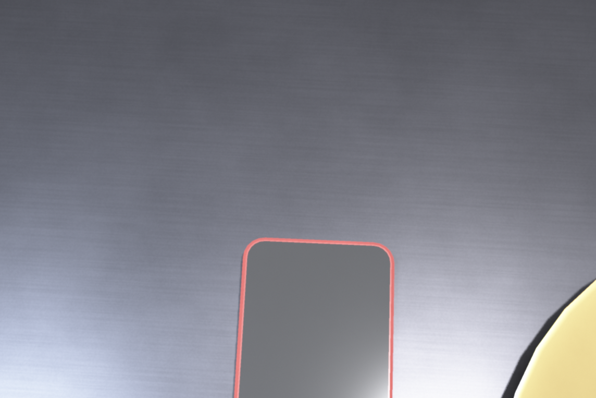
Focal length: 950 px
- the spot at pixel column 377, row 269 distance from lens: 16.9 inches
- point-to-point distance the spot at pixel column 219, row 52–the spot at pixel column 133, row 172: 2.9 inches
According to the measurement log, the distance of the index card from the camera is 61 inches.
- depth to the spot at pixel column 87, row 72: 18.4 inches
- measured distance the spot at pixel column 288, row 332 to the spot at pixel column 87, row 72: 6.5 inches
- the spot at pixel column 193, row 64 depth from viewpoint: 18.5 inches
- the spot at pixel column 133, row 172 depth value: 17.8 inches
